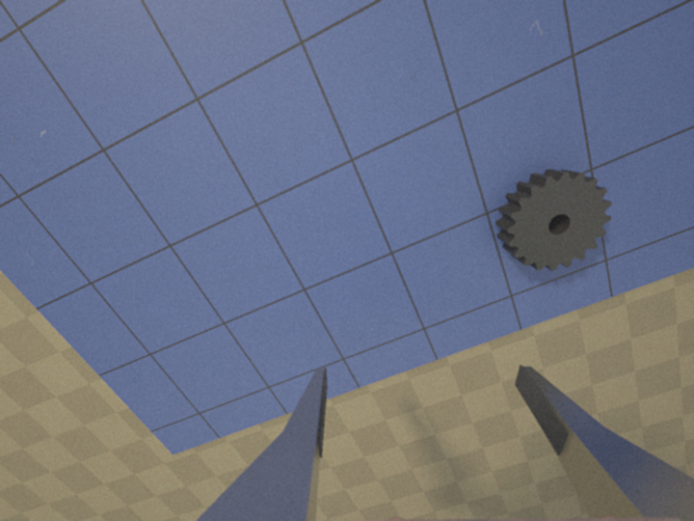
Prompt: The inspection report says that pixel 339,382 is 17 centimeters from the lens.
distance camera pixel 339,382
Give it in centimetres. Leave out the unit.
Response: 17

